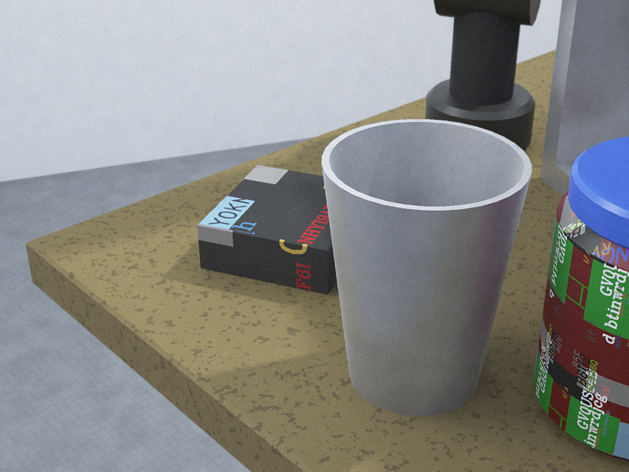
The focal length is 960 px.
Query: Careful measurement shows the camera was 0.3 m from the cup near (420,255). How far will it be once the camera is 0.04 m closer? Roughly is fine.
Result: 0.26 m
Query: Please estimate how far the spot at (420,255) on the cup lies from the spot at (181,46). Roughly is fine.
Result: About 1.99 m
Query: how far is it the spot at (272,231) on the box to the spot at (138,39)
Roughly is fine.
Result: About 1.85 m
